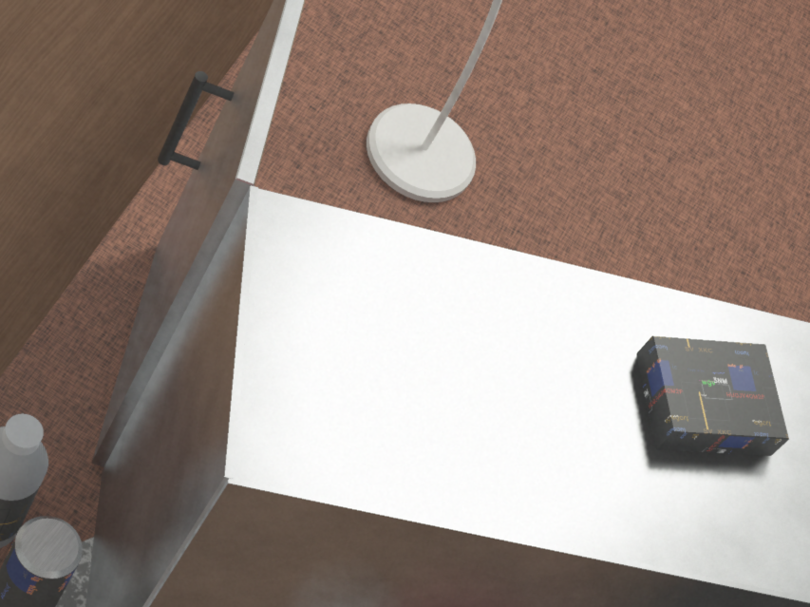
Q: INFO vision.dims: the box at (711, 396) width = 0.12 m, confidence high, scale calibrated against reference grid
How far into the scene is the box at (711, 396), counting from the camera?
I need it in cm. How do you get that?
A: True size = 12.0 cm (as stated)
Edge pixels: (644, 391), (779, 399)
Size in pixels = sqrt((779 - 644)^2 + (399 - 391)^2) = 135 px
Focal length ≈ 2070 px
Distance from the camera = focal length * true size / size in pixels = 2070 * 12.0 / 135 = 184.0 cm
